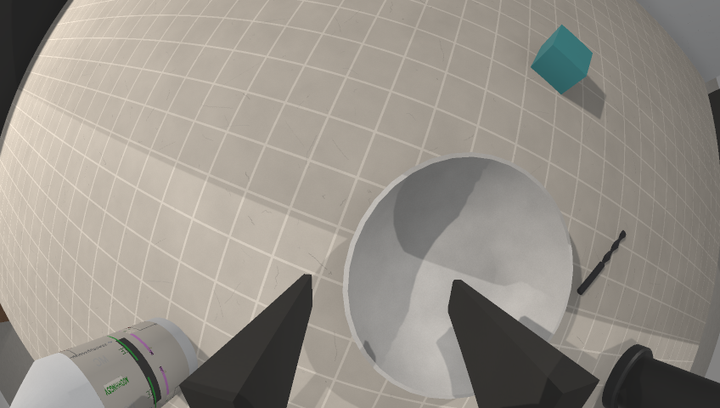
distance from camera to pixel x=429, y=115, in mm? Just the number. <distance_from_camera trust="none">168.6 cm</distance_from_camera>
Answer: 210
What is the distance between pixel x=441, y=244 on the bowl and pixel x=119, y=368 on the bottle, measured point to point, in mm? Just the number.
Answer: 241
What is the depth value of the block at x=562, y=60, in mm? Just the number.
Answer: 182
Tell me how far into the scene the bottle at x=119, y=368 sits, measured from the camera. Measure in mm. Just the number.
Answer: 106
